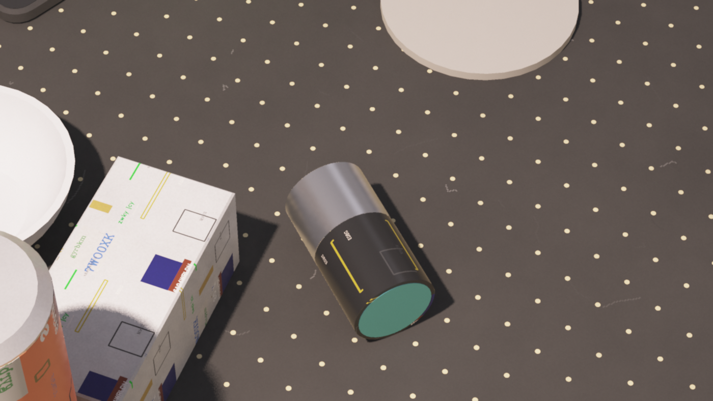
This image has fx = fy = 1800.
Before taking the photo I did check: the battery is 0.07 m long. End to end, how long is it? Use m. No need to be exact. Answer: It's 0.07 m long.
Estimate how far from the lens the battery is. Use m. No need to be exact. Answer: It's 0.67 m away.
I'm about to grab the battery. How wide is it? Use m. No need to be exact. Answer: 0.03 m wide.
